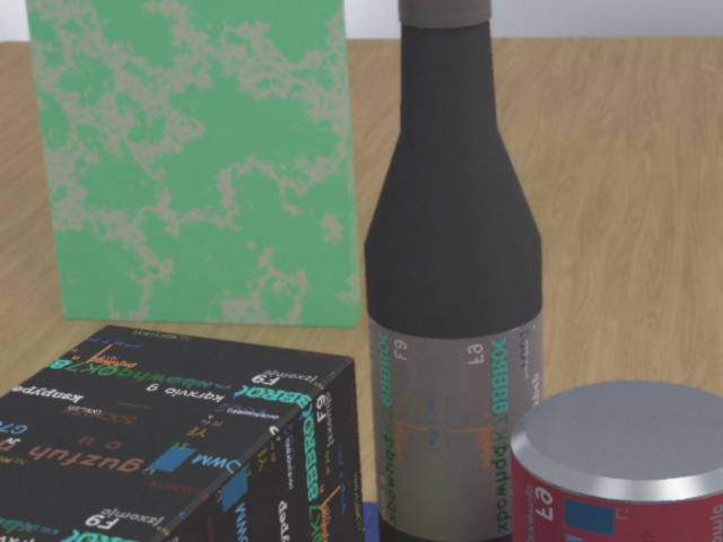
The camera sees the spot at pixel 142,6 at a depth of 2693 mm.
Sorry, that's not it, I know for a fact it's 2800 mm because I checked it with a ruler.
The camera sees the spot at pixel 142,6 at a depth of 2800 mm.
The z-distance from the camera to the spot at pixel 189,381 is 301 mm.
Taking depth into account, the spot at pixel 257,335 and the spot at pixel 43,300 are 486 mm apart.
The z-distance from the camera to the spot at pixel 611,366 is 2727 mm.
